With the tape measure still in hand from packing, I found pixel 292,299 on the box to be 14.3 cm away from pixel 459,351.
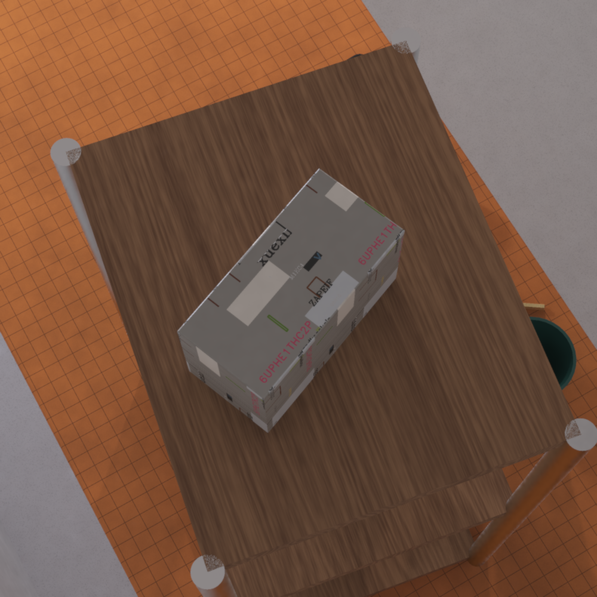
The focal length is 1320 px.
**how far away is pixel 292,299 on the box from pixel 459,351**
14.3 cm

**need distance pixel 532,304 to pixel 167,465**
44.5 cm

